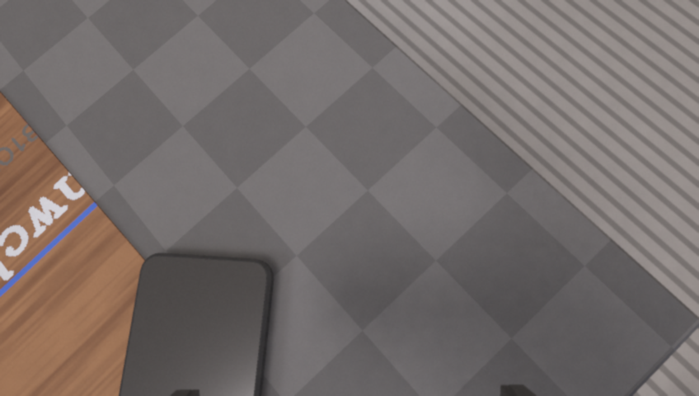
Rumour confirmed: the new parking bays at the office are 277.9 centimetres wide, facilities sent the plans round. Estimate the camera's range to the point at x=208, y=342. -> Roughly 22.4 centimetres from the viewpoint.
